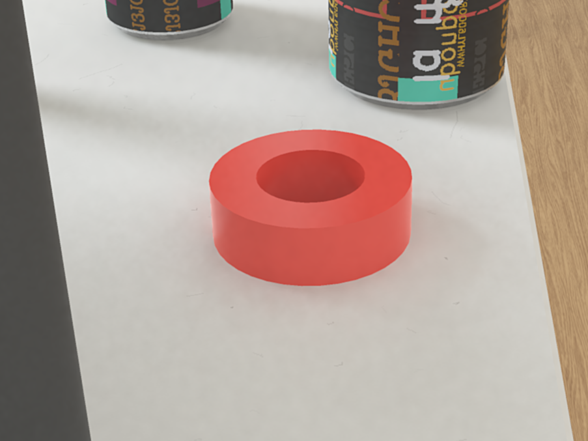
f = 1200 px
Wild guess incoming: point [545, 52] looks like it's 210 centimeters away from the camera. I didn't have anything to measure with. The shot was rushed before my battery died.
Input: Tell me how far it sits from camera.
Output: 234.6 centimeters
